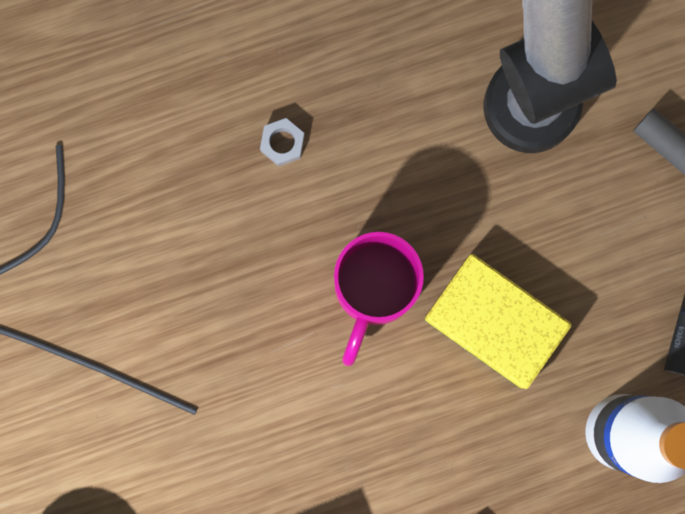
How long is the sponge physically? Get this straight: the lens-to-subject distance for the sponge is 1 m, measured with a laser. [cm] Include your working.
Depth = 100.0 cm (as stated)
Opposite edges: (447, 286), (548, 358)
Size in the image = sqrt((548 - 447)^2 + (358 - 286)^2) = 124 px
Focal length: about 1580 px
Real size = depth * size in the image / focal length = 100.0 * 124 / 1580 = 7.8 cm
